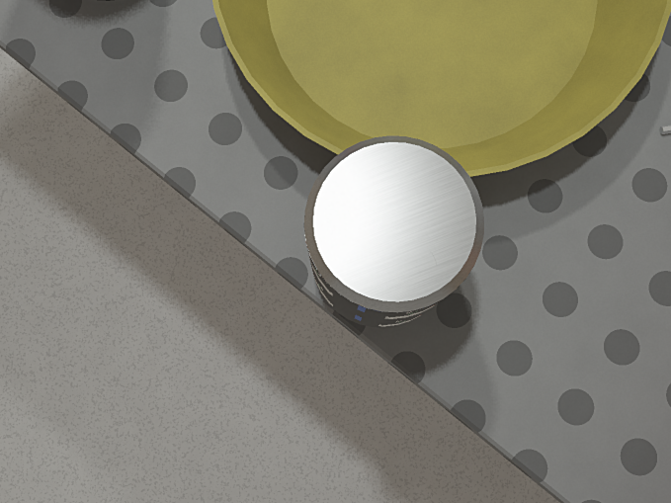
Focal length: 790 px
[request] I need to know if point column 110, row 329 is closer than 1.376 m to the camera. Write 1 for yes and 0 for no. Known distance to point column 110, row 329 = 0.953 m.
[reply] 1
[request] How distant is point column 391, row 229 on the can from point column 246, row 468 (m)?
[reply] 0.741
